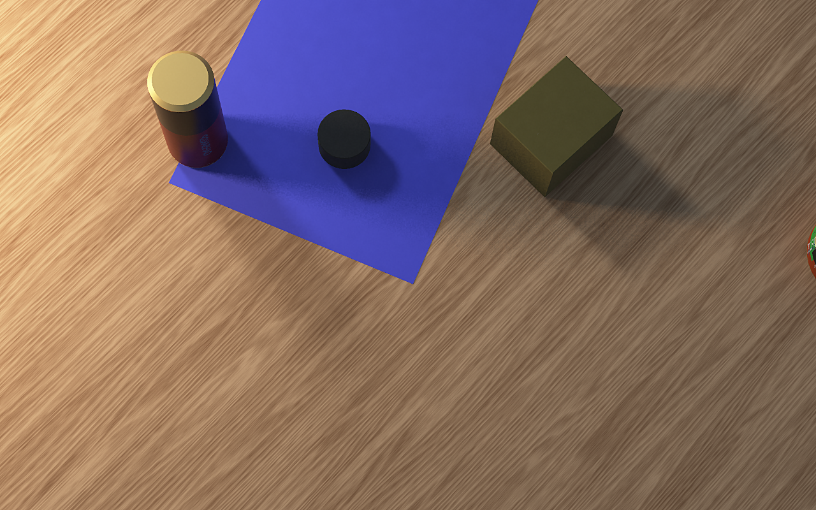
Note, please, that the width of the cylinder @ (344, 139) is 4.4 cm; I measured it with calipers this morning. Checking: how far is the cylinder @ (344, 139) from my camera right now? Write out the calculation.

Physical span ≈ 4.4 cm (given)
Edges: (318, 139), (370, 139)
Apparent span = 370 - 318 = 52 px
Focal length ≈ 1500 px
Depth = focal length · physical span / apparent span = 1500 · 4.4 / 52 = 126.9 cm
